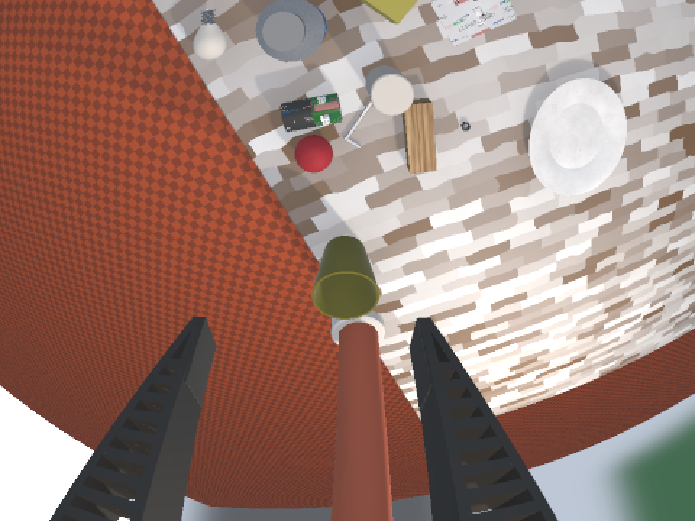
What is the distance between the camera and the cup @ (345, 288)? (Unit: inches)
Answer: 19.1 in
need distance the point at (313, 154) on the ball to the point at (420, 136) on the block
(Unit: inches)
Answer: 4.7 in
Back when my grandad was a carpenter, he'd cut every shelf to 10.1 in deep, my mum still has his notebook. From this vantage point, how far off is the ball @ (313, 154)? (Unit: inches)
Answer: 14.2 in
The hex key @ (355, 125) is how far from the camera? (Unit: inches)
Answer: 14.8 in
